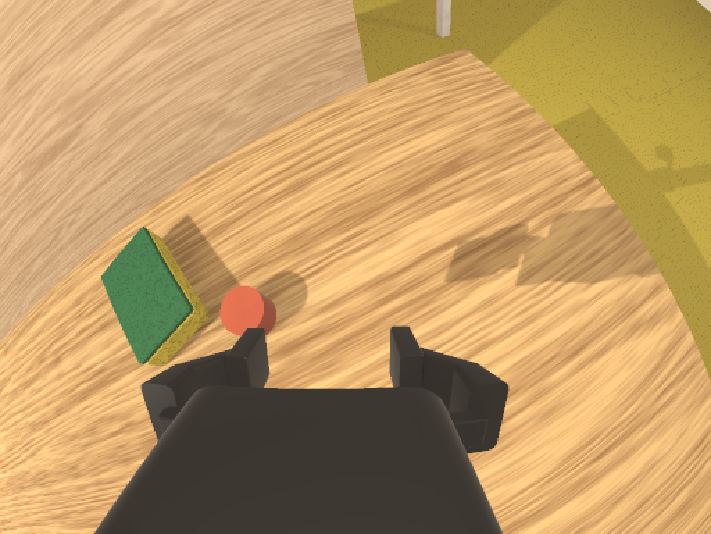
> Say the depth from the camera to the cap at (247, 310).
22.7 cm
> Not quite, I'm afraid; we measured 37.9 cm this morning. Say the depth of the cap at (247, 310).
37.9 cm
